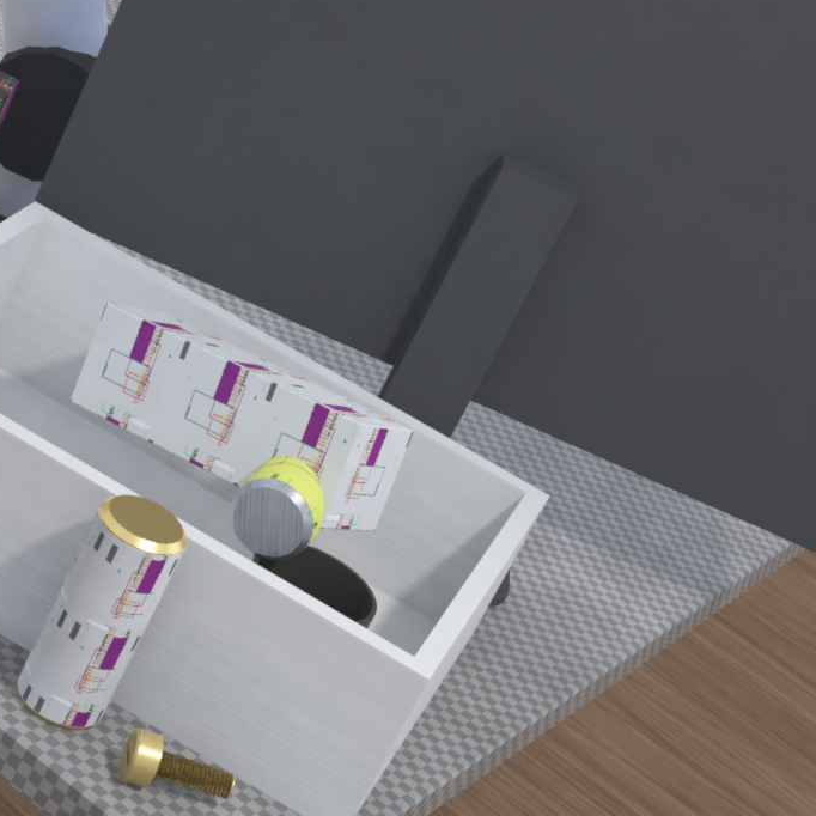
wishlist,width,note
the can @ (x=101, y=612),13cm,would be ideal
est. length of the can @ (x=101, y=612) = 14cm
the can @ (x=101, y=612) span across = 5cm
